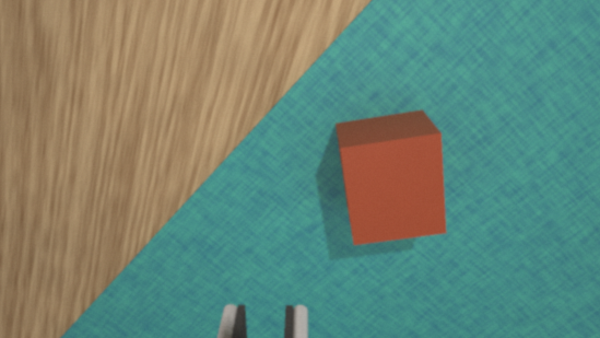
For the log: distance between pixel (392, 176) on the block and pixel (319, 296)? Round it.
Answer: ~0.11 metres
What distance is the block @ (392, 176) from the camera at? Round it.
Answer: Looks like 0.22 metres.
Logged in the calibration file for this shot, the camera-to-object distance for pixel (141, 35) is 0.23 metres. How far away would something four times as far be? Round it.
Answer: That would be 0.92 metres.
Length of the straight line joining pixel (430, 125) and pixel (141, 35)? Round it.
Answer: 0.15 metres
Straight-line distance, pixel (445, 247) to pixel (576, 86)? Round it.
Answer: 0.11 metres
